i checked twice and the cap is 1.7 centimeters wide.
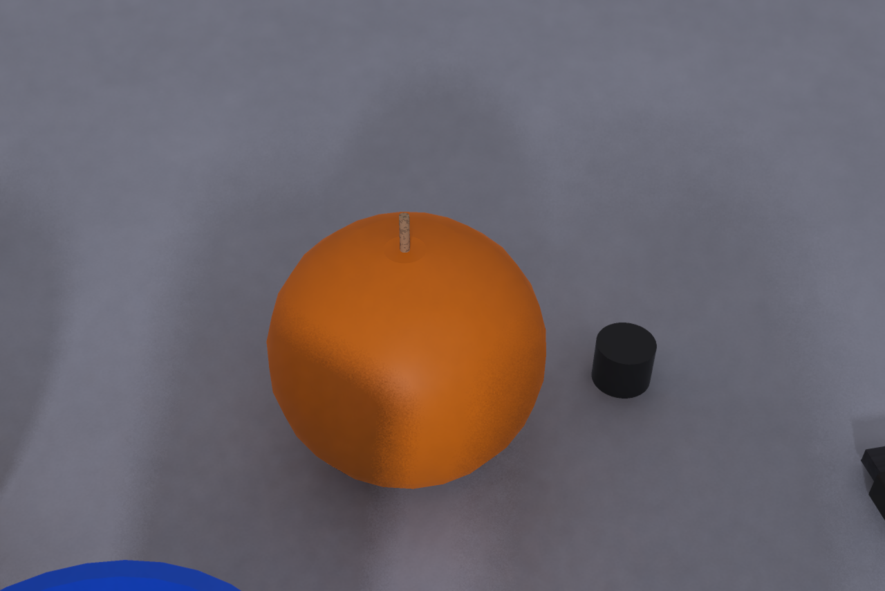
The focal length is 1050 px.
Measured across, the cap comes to 1.7 centimeters.
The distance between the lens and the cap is 30.3 centimeters.
